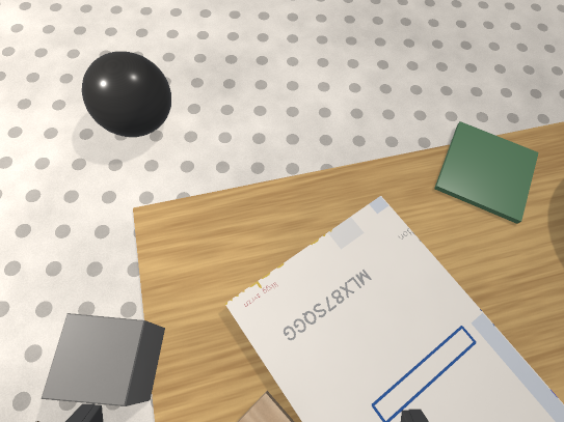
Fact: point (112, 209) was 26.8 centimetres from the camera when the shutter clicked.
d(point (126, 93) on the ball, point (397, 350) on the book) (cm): 22.8
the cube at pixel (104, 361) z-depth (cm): 19.1
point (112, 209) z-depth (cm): 26.8
